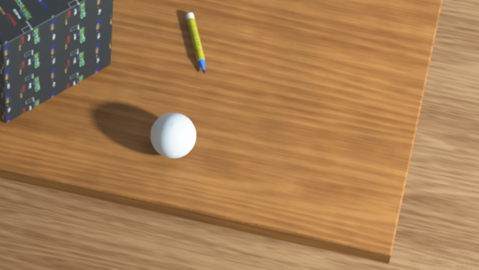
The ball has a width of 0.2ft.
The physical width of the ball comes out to 0.2ft.
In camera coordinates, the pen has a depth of 12.6ft.
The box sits 11.9ft from the camera.
